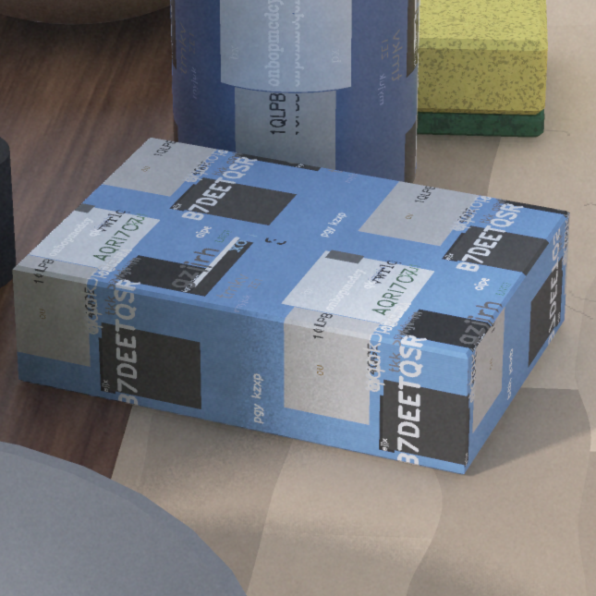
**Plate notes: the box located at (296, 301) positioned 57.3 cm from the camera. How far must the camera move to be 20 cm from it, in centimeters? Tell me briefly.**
That comes to 37.3 cm.

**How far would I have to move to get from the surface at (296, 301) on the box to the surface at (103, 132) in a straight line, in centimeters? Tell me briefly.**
15.5 cm

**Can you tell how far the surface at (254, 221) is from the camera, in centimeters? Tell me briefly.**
It's 60.5 cm away.

